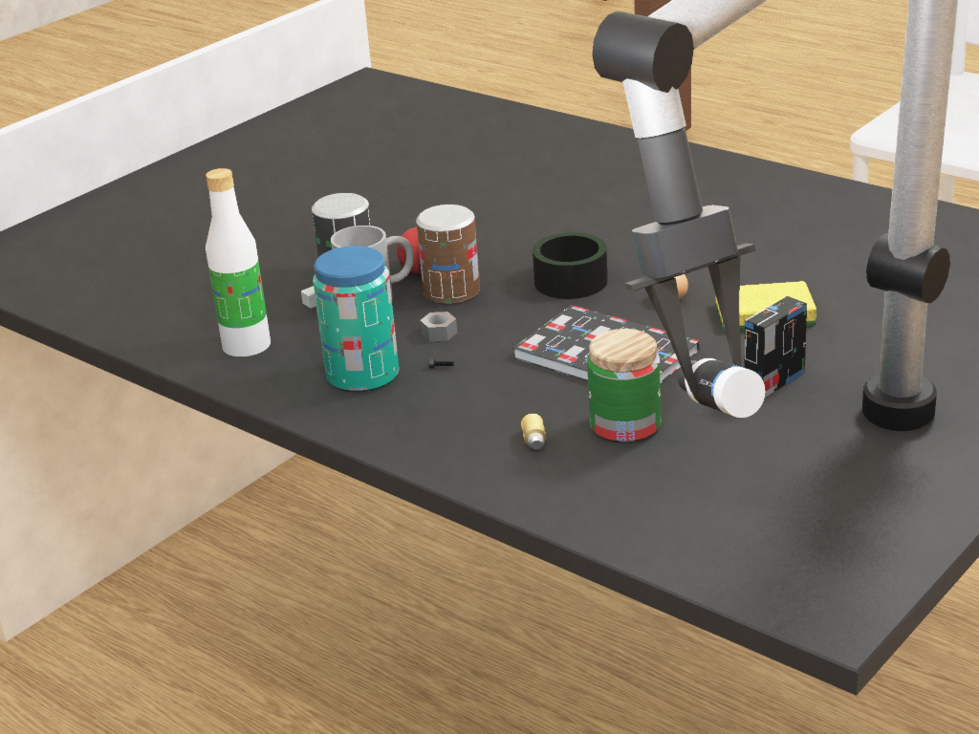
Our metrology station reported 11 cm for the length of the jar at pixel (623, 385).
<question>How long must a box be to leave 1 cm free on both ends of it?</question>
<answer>13 cm</answer>
